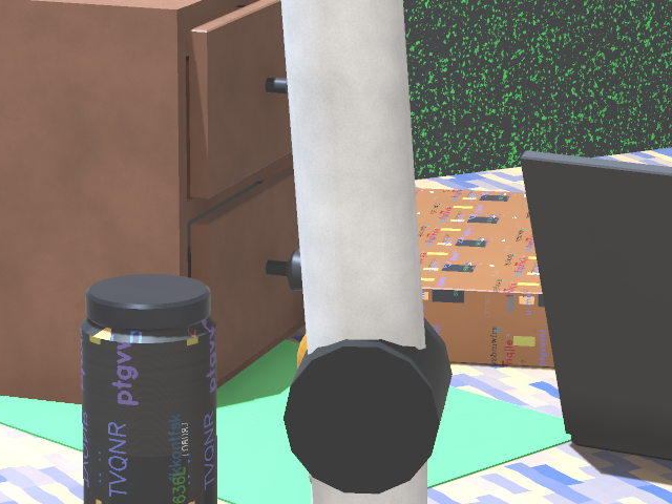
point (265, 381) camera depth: 6.2 ft
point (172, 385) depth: 5.1 ft
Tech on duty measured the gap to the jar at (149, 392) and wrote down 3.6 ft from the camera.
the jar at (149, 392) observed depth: 3.6 ft
